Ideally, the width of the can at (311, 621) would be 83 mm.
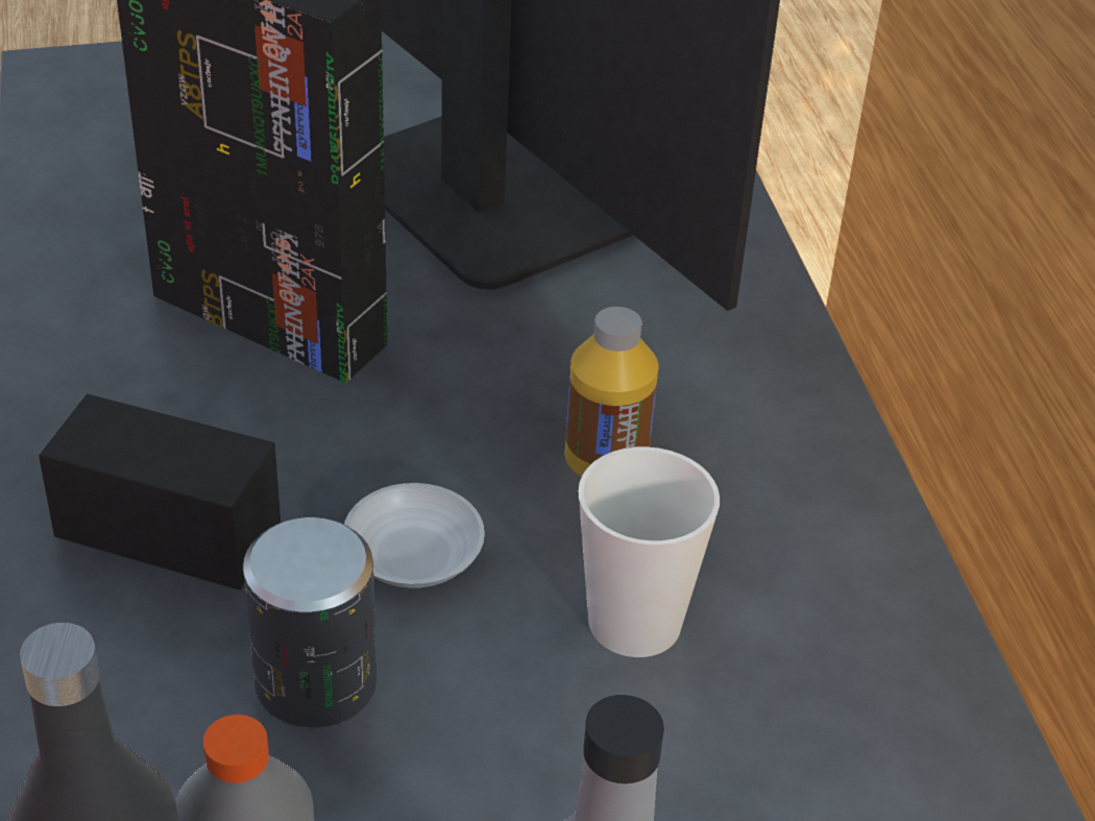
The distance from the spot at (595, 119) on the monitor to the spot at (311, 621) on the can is 479 mm.
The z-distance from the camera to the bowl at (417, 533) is 1201 mm.
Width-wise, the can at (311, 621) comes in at 72 mm.
